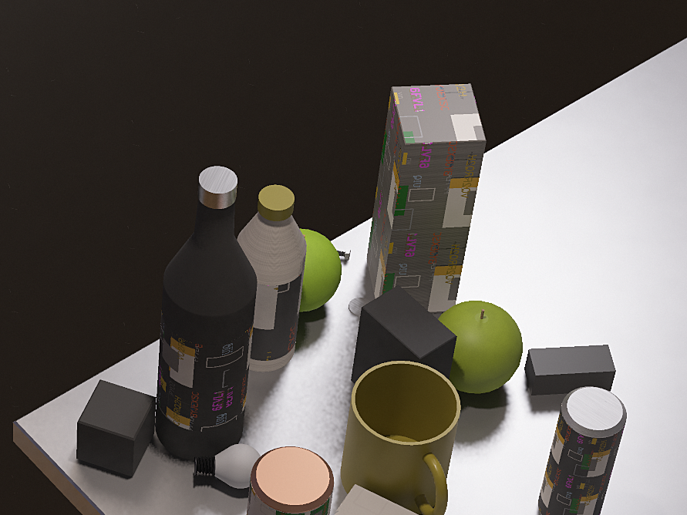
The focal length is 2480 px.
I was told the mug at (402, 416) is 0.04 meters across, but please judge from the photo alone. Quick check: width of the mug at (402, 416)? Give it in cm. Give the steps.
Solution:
Depth ≈ 203.7 cm
Opposite edges: (346, 430), (453, 445)
Span in pixels = √((453 - 346)² + (445 - 430)²) = 108 px
Real span = depth · span in pixels / focal length = 203.7 · 108 / 2480 = 8.9 cm
